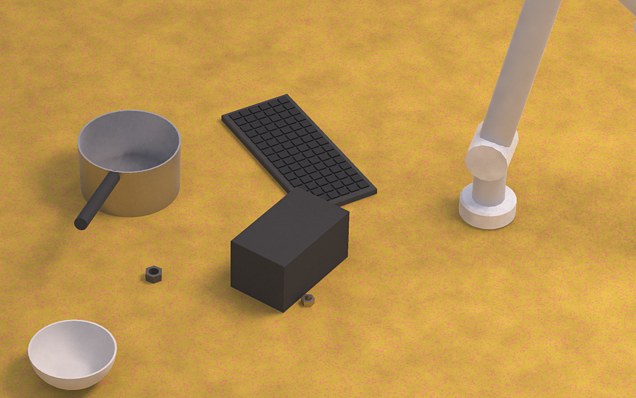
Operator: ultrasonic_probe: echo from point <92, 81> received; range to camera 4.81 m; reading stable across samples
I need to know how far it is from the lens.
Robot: 4.81 m.
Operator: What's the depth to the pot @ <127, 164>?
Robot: 4.62 m.
